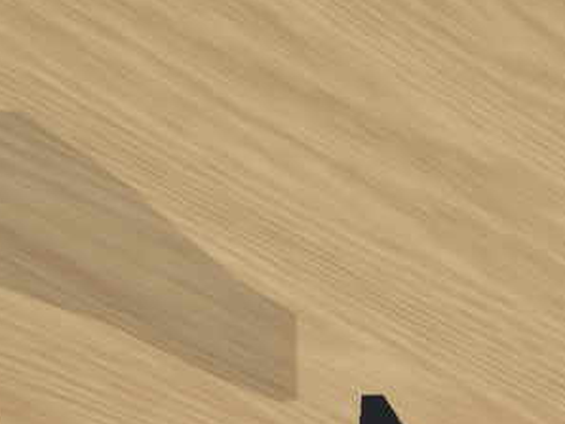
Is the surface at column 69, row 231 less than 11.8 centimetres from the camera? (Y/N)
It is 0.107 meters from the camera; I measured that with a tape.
Y.
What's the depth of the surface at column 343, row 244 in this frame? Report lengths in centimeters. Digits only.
12.1
